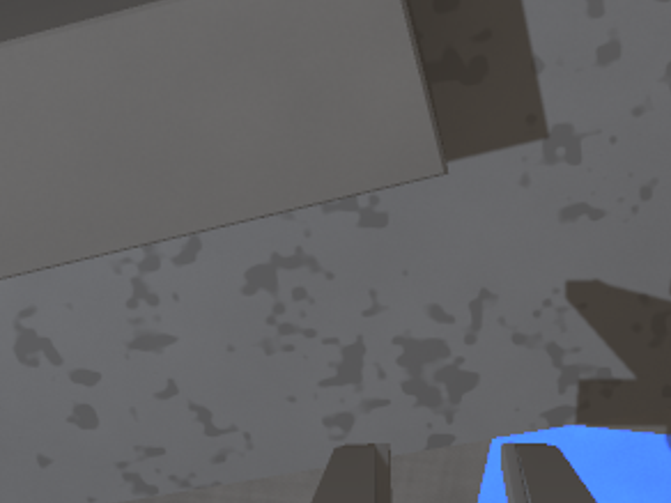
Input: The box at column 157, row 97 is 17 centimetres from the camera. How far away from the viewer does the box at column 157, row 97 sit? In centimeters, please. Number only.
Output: 17
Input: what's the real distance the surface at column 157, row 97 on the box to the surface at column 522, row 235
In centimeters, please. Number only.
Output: 10.5
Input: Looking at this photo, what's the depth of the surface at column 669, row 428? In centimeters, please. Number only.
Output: 26.9
